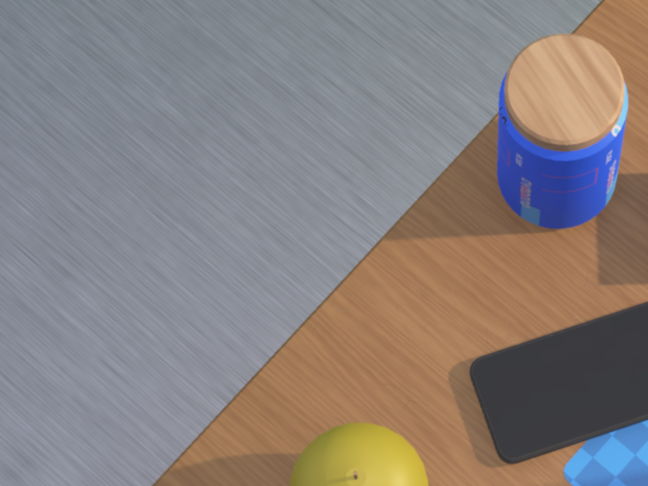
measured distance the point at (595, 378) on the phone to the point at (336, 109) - 3.5 ft.
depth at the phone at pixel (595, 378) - 4.9 ft.
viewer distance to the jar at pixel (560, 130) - 4.6 ft.
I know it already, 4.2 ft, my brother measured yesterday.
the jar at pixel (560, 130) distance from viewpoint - 4.2 ft.
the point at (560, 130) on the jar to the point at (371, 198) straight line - 3.3 ft.
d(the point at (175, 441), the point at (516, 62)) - 3.3 ft.
